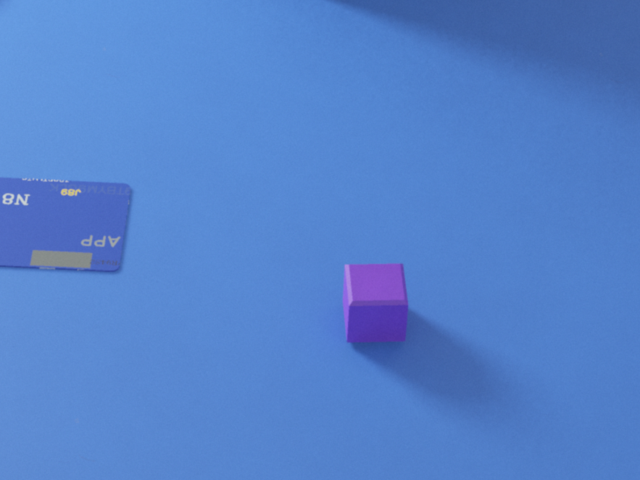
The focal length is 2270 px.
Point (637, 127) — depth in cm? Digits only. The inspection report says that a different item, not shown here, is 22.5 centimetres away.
101.2
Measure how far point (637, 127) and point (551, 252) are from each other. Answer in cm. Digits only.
9.4
